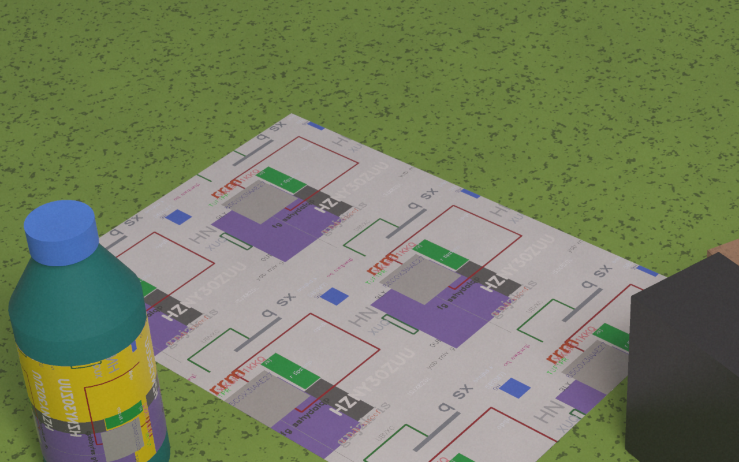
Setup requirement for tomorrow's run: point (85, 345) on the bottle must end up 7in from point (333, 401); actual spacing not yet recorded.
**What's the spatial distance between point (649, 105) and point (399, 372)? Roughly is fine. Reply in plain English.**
Straight line: 11in.

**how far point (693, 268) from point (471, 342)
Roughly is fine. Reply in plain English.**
The distance is about 6in.

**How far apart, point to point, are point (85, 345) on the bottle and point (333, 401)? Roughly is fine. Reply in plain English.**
Looks like 6in.

